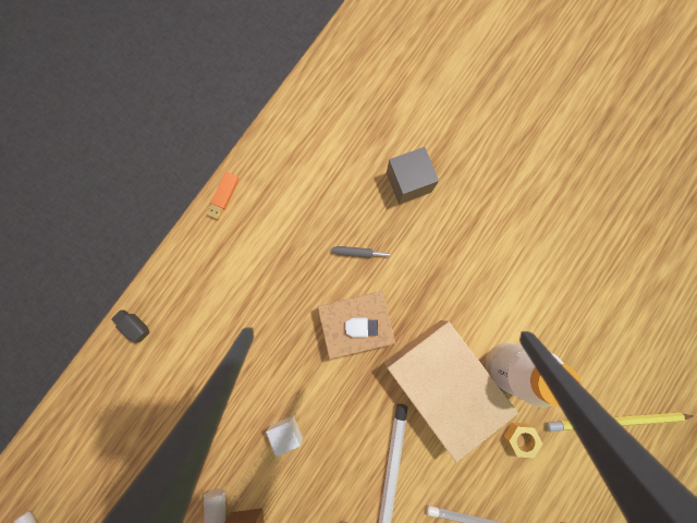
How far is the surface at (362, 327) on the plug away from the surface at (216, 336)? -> Approx. 144 mm.
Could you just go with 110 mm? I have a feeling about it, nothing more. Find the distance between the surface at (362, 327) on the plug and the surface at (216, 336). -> Approx. 144 mm.
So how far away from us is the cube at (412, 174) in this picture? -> Approx. 353 mm.
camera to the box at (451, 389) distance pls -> Approx. 329 mm.
